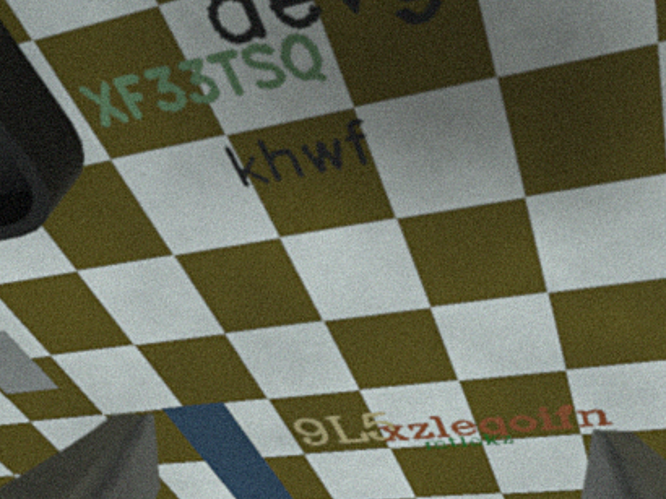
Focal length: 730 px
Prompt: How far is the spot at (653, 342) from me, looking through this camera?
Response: 218 mm

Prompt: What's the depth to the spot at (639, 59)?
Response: 161 mm

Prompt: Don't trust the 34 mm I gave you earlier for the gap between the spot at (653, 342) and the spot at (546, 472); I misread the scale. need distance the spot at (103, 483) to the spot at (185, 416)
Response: 187 mm

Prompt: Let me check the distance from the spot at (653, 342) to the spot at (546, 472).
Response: 82 mm

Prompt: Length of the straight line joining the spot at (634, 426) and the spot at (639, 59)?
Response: 141 mm

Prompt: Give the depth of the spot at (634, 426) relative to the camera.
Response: 247 mm

